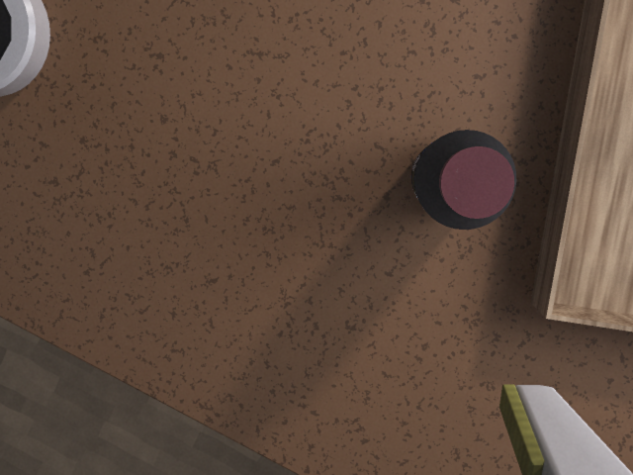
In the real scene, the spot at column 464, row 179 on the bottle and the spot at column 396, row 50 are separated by 178 millimetres, point to point.
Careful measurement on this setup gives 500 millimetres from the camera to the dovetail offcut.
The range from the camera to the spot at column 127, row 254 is 438 millimetres.
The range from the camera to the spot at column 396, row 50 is 394 millimetres.
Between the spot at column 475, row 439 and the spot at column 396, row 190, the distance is 185 millimetres.
